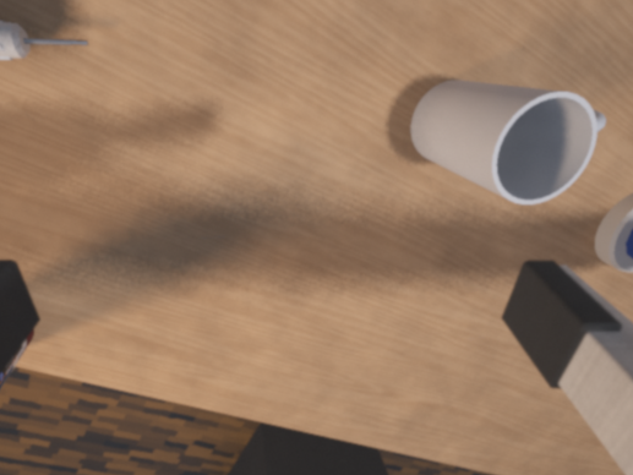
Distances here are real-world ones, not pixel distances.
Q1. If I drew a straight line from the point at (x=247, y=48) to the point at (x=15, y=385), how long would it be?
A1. 133.2 cm

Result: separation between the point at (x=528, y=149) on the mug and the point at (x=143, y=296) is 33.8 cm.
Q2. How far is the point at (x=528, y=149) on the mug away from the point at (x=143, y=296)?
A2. 33.8 cm

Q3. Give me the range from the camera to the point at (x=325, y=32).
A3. 28.9 cm

